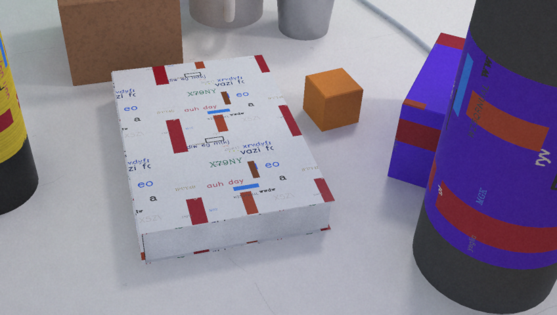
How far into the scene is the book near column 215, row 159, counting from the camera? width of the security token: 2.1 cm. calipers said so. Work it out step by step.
Real size: about 12.1 cm
Edges: (126, 168), (303, 138)
Apparent size = sqrt((303 - 126)^2 + (168 - 138)^2) = 180 px
Focal length: about 650 px
Distance from the camera = focal length * real size / apparent size = 650 * 12.1 / 180 = 43.7 cm
